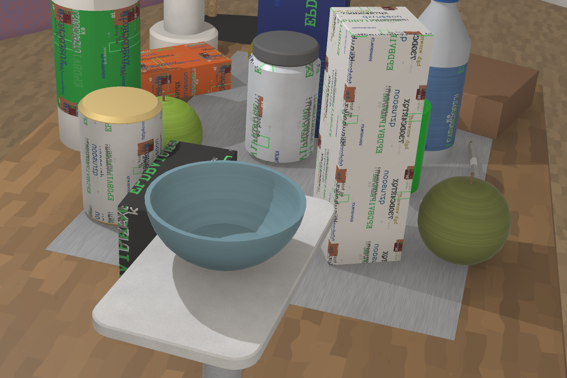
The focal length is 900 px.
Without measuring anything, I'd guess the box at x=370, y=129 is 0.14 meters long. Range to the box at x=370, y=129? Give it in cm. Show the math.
Real size ≈ 22.2 cm
Opposite edges: (360, 263), (383, 6)
Size in pixels = √((383 − 360)² + (263 − 6)²) = 258 px
Distance from the camera = focal length × real size / size in pixels = 900 × 22.2 / 258 = 77.4 cm
